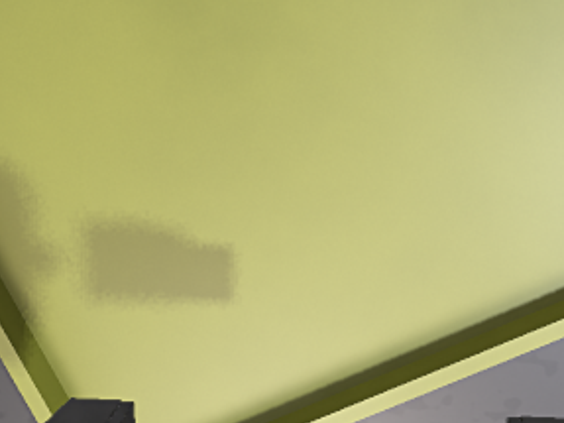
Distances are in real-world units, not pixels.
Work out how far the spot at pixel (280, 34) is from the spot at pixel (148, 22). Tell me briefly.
Around 4.1 cm.

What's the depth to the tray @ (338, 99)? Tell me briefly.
Maybe 23.4 cm.

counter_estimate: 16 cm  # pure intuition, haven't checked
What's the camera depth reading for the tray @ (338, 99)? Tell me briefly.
23.4 cm, roughly.

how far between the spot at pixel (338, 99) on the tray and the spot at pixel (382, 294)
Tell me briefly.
Roughly 6.5 cm in a straight line.

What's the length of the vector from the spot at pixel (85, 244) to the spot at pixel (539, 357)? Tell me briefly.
About 15.7 cm apart.

